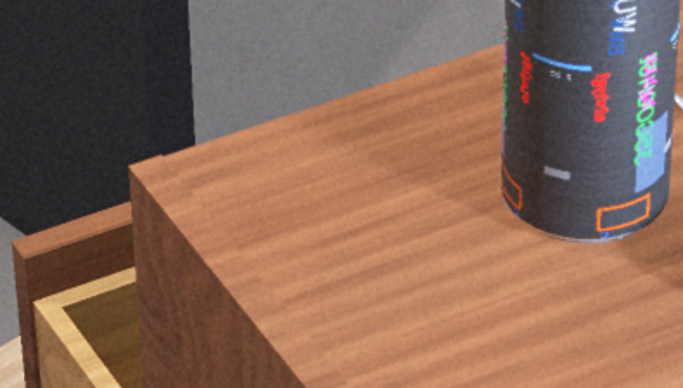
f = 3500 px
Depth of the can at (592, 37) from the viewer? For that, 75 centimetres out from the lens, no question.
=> 75 centimetres
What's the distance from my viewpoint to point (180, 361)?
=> 82.3 centimetres
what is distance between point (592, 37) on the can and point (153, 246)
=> 12.6 centimetres
